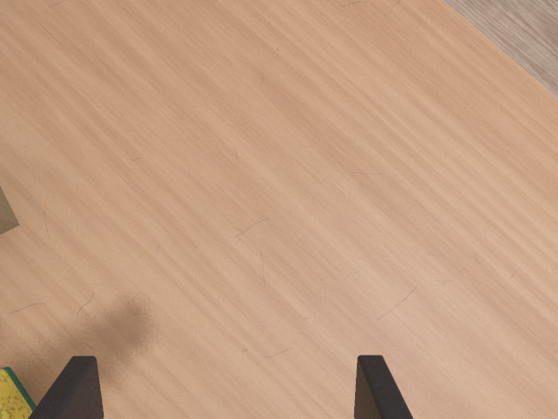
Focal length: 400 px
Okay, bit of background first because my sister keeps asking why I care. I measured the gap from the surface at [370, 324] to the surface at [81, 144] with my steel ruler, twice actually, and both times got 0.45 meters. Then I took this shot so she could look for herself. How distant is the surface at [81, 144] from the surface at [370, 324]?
0.45 meters
